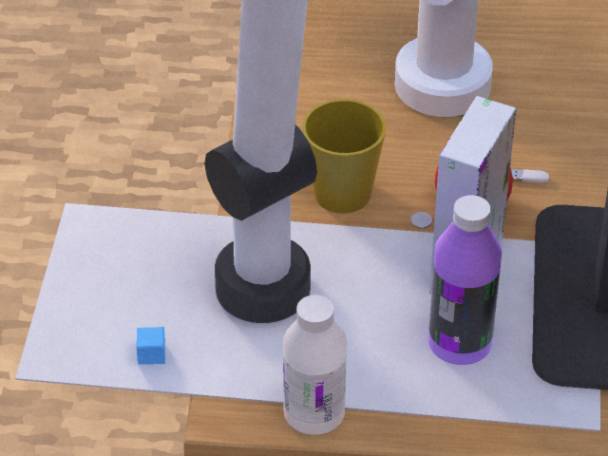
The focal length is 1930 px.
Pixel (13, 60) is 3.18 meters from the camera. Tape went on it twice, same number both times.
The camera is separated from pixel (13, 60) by 3.18 meters.
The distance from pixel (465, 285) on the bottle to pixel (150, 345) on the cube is 0.3 meters.
